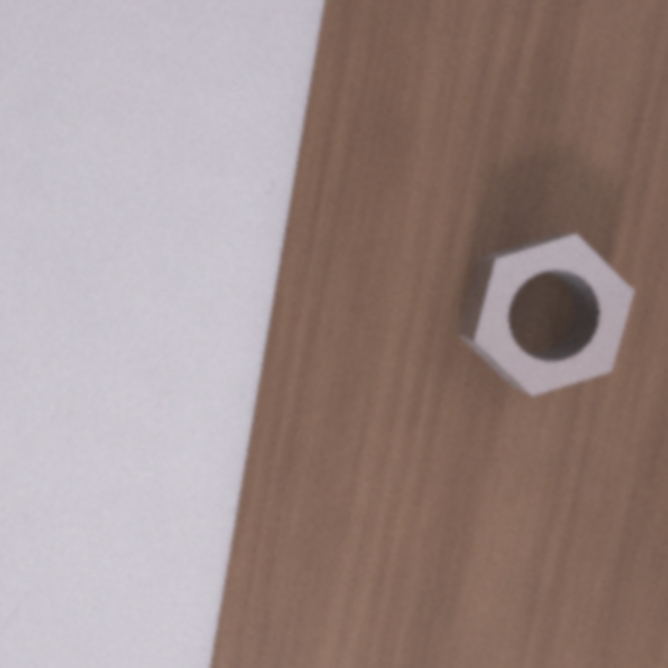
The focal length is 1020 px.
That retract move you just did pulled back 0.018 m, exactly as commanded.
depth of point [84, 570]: 0.248 m
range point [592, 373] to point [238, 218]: 0.089 m
